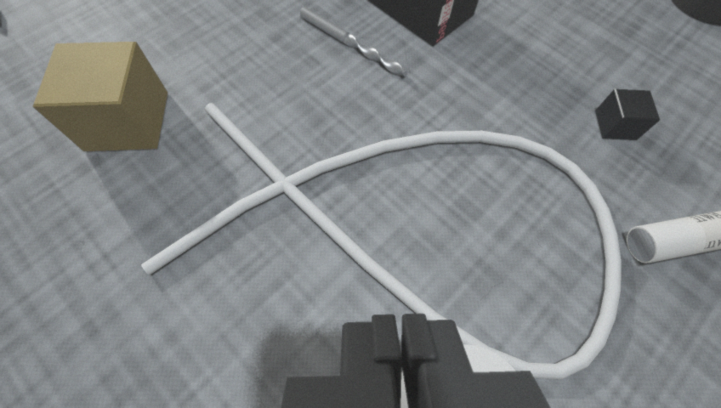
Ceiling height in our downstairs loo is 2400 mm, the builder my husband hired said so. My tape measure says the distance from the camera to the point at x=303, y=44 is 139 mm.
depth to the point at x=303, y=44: 139 mm
